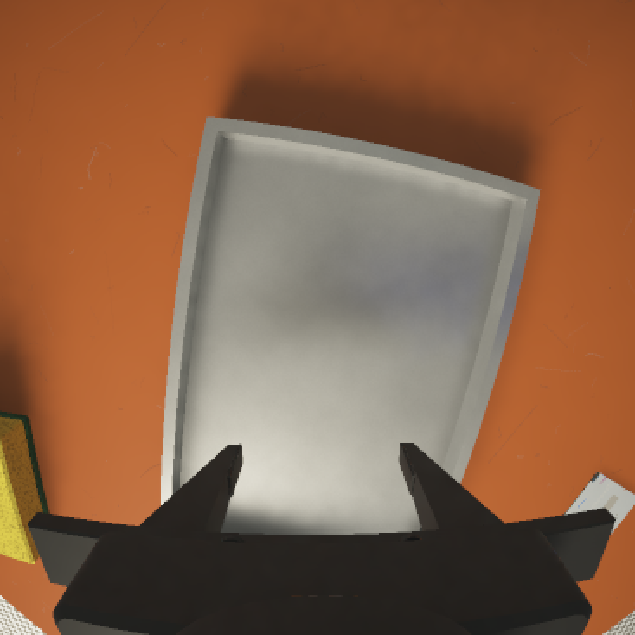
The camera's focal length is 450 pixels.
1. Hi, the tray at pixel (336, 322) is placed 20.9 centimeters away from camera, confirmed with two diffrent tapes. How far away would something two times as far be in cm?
41.8 centimeters
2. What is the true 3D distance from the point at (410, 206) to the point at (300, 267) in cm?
5.8 centimeters
